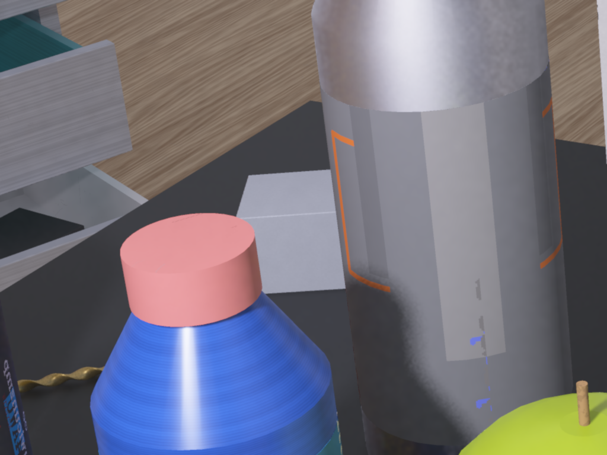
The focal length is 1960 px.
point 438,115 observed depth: 49.7 centimeters.
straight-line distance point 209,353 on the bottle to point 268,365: 1.4 centimeters.
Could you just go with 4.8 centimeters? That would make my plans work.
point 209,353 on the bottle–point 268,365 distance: 1.4 centimeters.
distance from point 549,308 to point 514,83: 6.9 centimeters.
